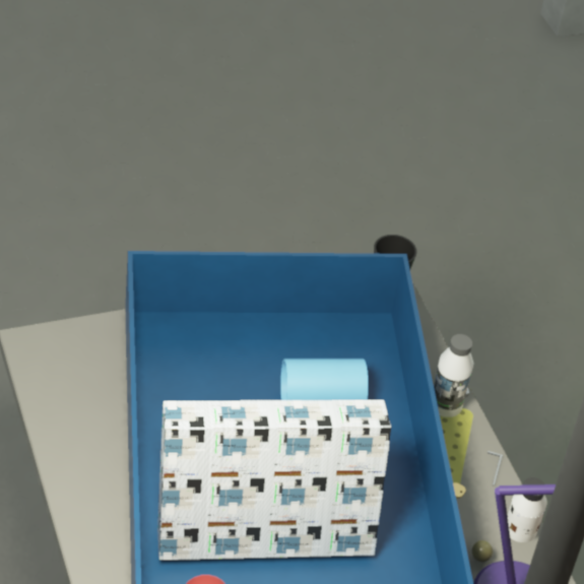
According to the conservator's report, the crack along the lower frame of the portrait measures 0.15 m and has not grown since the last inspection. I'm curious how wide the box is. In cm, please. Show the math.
Depth ≈ 197.5 cm
Edge pixels: (159, 480), (383, 478)
Apparent size = √((383 − 159)² + (480 − 478)²) = 224 px
Focal length ≈ 1610 px
Real size = depth × apparent size ÷ focal length = 197.5 × 224 ÷ 1610 = 27.5 cm
